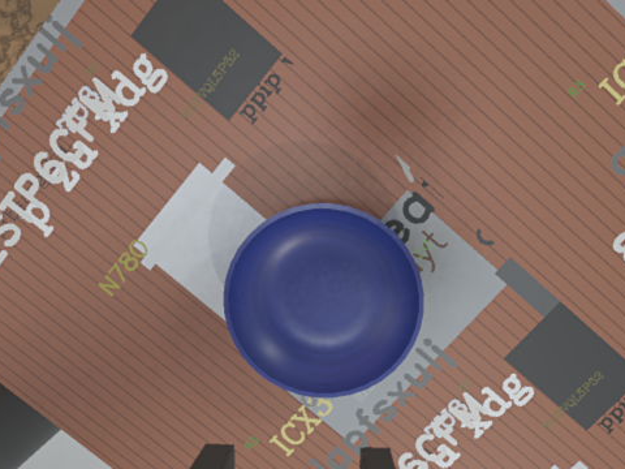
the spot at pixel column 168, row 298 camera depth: 305 mm.
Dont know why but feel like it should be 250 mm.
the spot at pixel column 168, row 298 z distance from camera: 305 mm.
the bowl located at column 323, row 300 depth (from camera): 291 mm.
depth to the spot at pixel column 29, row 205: 304 mm.
